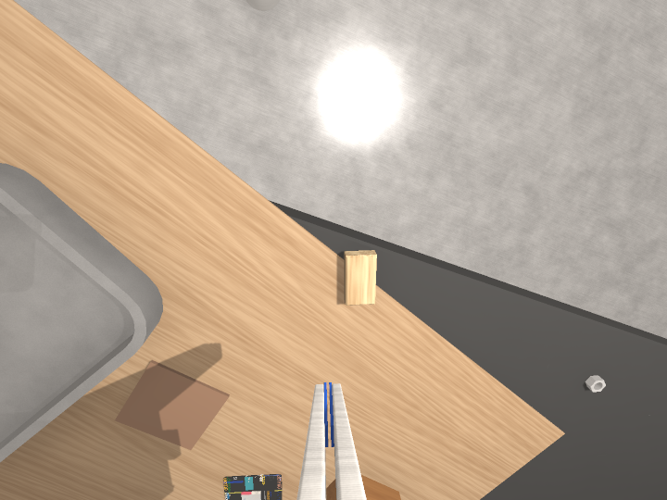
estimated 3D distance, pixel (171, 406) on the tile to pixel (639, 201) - 130.5 centimetres.
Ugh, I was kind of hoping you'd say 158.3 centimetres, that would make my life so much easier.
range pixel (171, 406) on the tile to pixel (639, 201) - 130.5 centimetres.
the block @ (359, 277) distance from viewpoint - 25.3 centimetres.
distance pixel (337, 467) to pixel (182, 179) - 19.6 centimetres.
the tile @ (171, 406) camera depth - 29 centimetres.
